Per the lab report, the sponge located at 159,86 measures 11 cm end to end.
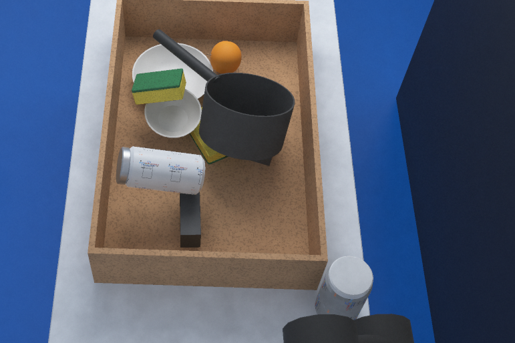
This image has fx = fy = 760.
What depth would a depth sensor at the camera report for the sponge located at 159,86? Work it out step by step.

Actual size = 11.0 cm (from the question)
Endpoints: (131, 90), (186, 83)
Size in the image = sqrt((186 - 131)^2 + (90 - 83)^2) = 55 px
Depth = focal length * actual size / size in the image = 760 * 11.0 / 55 = 152.0 cm
